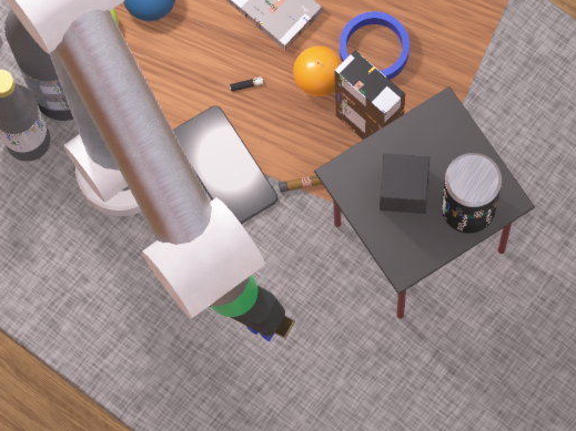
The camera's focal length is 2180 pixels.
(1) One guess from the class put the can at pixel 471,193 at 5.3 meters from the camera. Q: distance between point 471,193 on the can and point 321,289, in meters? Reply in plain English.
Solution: The straight-line distance between point 471,193 on the can and point 321,289 is 0.4 meters.
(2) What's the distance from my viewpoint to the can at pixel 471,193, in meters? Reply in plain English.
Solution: Along the camera's viewing axis, the can at pixel 471,193 is 2.5 meters out.
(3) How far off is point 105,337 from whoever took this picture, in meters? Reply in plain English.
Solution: Point 105,337 has a depth from the camera of 2.8 meters.
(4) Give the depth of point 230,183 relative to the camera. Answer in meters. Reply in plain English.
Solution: Relative to the camera, point 230,183 sits at a depth of 2.9 meters.
